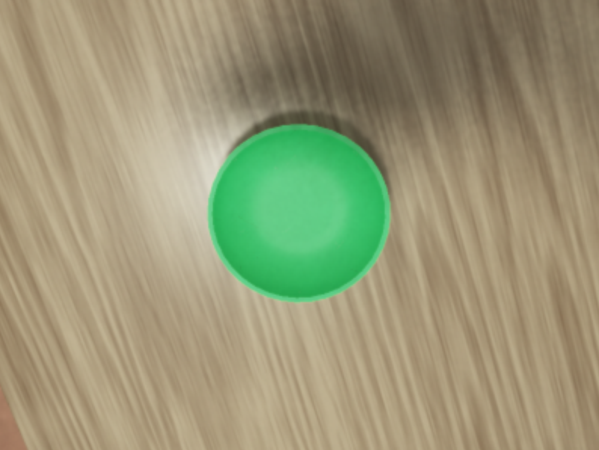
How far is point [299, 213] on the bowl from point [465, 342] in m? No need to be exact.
0.14 m
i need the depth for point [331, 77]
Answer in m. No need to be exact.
0.4 m
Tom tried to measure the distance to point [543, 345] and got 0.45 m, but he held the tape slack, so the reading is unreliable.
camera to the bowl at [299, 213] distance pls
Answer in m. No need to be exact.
0.41 m
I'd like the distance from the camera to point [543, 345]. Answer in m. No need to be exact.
0.44 m
